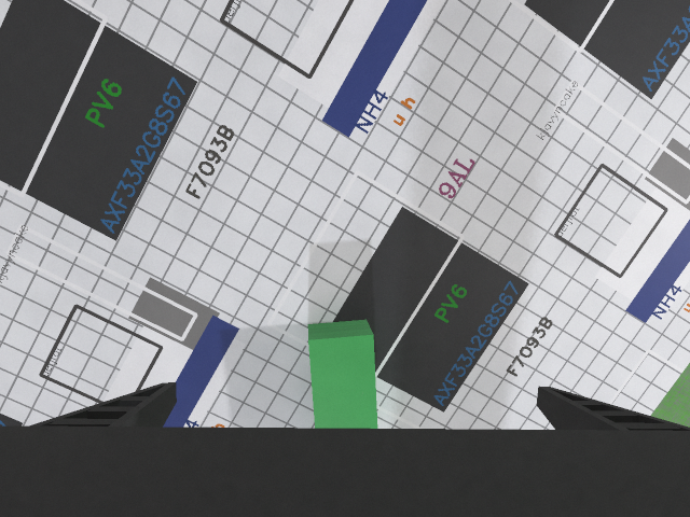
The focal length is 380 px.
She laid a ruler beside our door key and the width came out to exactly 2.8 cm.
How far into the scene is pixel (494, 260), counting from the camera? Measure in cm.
20.5 cm
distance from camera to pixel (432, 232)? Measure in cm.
19.9 cm
